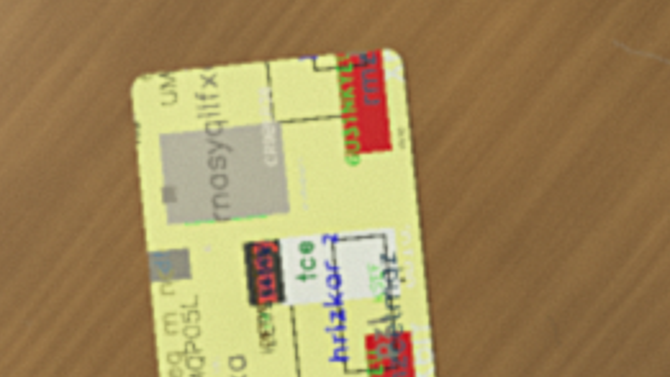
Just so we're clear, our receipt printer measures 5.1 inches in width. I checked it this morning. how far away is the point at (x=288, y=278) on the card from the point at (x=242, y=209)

around 0.6 inches

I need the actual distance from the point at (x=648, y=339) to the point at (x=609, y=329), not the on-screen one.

around 0.3 inches

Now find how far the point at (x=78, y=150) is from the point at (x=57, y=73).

around 0.6 inches

